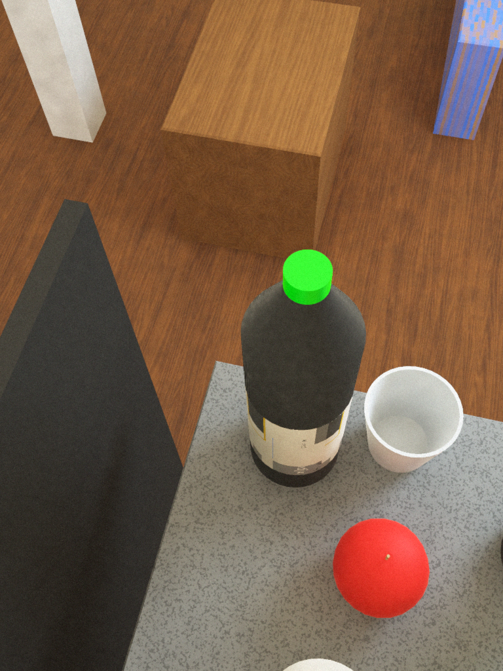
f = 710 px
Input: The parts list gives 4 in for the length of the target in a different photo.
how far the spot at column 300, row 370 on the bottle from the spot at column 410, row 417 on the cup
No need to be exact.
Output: 11 in
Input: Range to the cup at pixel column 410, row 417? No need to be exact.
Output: 28 in
